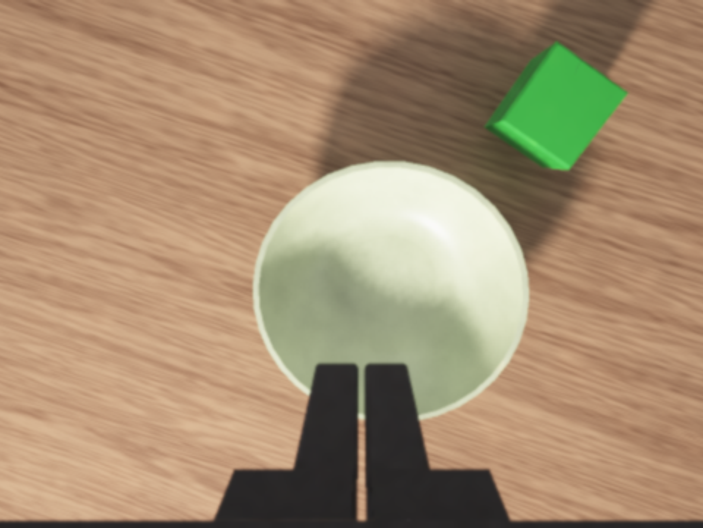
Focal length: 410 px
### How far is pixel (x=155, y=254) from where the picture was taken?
10.8 inches

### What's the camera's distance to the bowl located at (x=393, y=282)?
10.1 inches

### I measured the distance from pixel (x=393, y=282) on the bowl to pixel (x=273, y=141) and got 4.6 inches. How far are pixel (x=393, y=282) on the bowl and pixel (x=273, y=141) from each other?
4.6 inches

